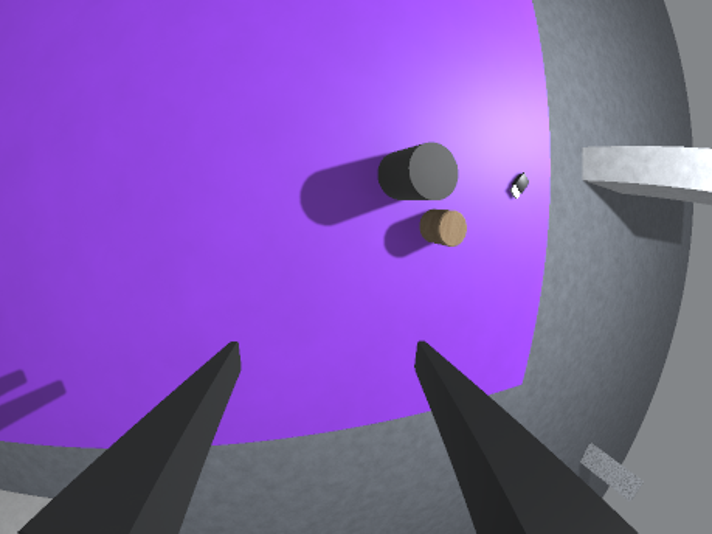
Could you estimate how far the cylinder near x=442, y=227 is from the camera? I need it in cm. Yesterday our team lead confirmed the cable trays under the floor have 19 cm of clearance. 30.4
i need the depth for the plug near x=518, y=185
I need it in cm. 36.6
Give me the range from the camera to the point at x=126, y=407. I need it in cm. 26.1
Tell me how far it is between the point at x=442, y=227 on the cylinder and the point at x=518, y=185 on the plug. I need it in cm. 14.6
